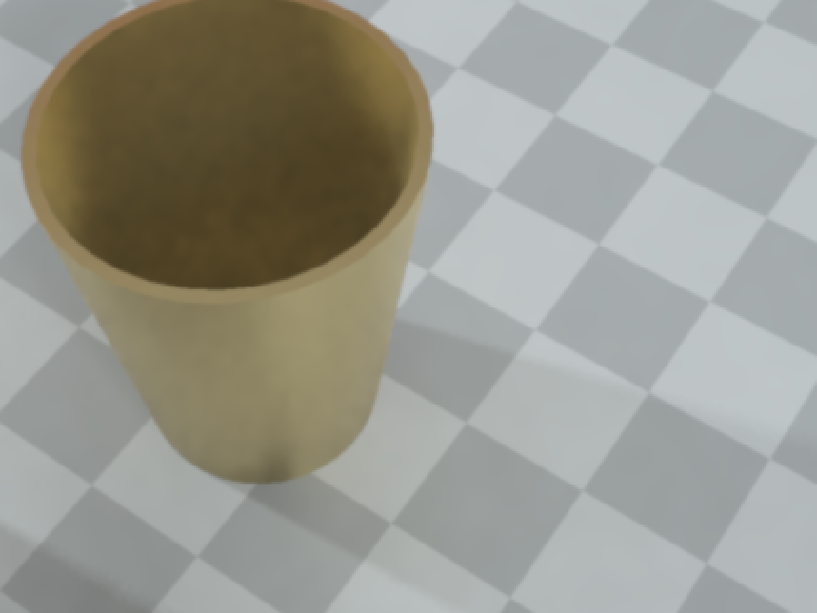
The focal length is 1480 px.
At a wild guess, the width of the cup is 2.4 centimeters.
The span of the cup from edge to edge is 7.8 centimeters.
